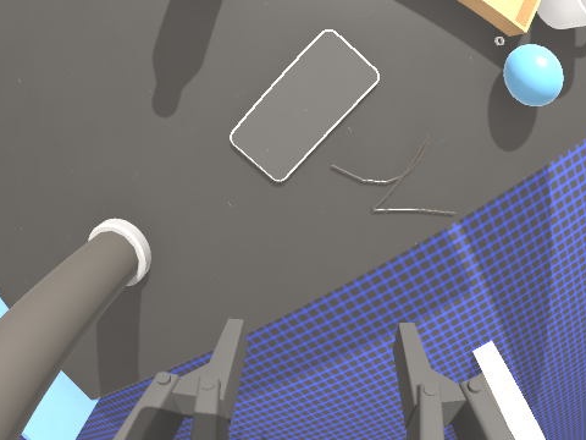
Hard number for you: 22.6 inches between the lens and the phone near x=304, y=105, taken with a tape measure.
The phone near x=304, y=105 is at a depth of 22.6 inches.
